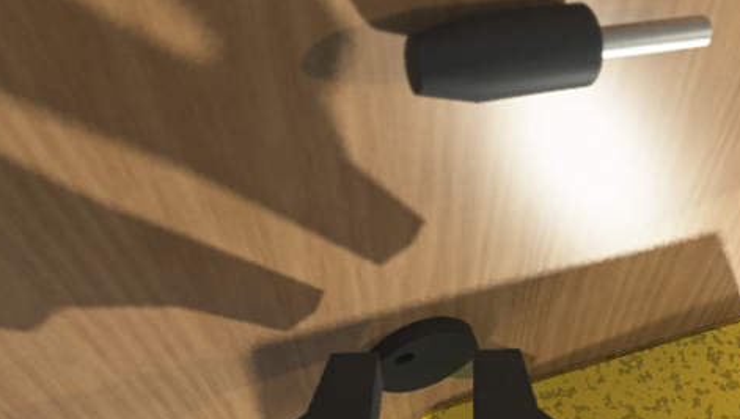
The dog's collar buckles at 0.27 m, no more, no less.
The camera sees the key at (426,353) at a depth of 0.14 m.
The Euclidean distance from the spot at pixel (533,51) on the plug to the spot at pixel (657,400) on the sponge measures 0.12 m.
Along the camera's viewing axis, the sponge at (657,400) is 0.17 m out.
